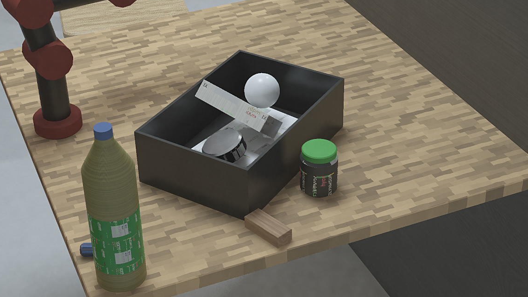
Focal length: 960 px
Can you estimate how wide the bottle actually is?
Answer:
9 cm or so.
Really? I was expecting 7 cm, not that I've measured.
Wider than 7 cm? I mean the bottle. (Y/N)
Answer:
Y
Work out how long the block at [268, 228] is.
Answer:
It comes to about 9 cm.
